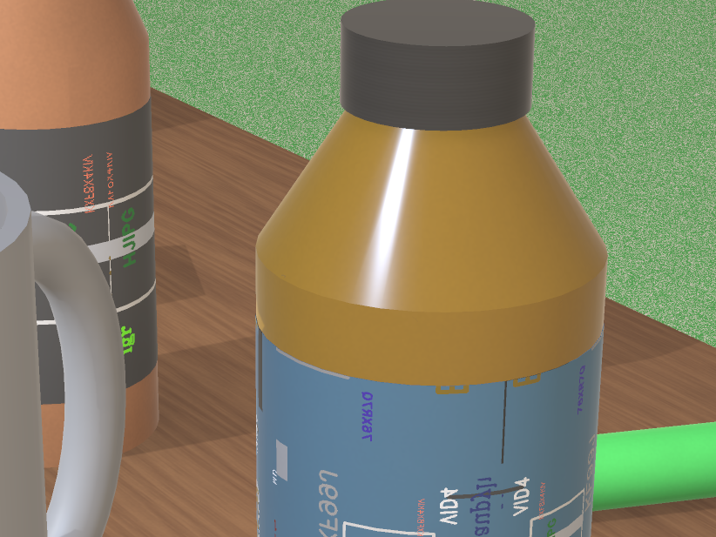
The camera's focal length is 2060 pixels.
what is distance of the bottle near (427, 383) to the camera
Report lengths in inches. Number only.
12.2

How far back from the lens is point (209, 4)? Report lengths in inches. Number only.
156.7

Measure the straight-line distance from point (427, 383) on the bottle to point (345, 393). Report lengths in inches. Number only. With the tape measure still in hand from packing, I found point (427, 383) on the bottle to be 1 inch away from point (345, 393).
1

